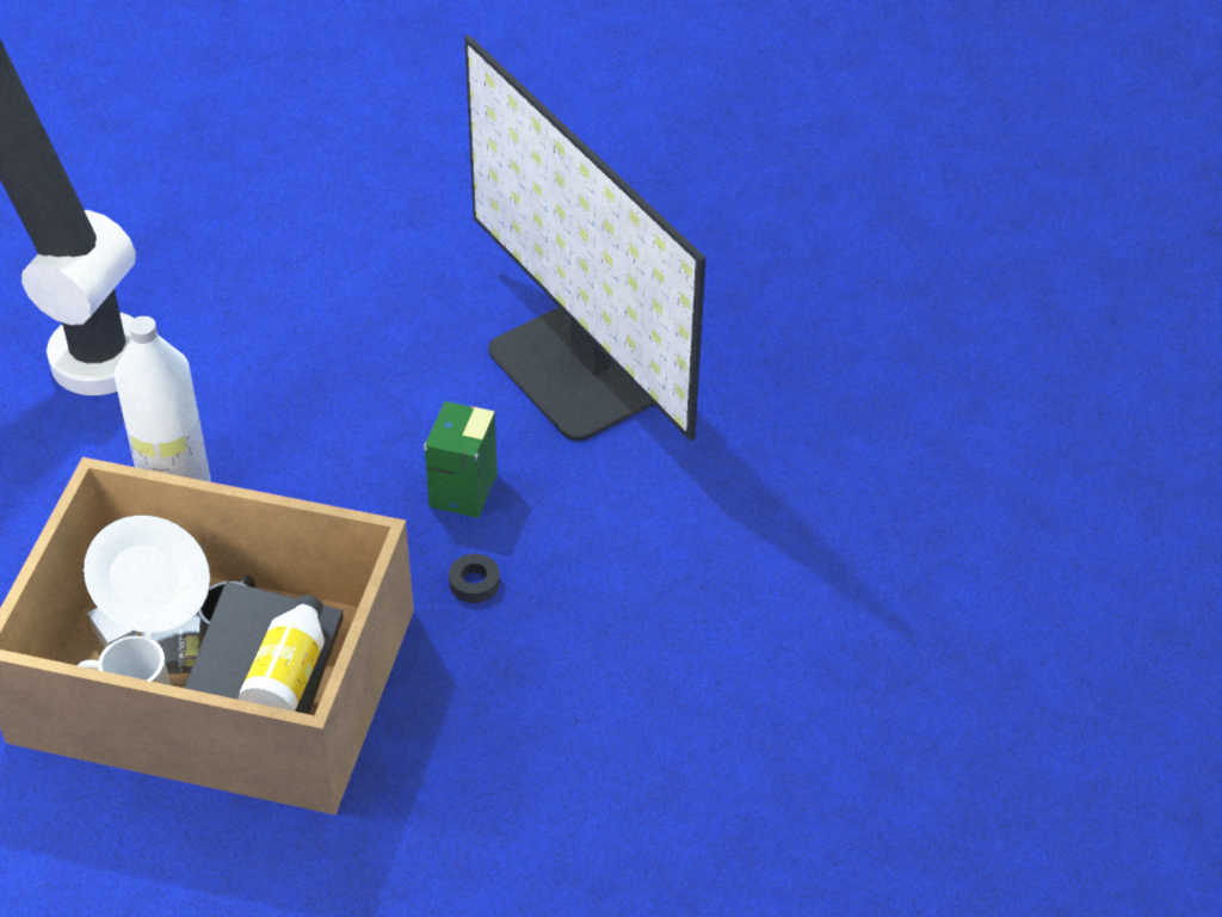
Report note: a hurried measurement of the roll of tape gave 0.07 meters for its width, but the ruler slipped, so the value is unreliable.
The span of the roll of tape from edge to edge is 0.06 meters.
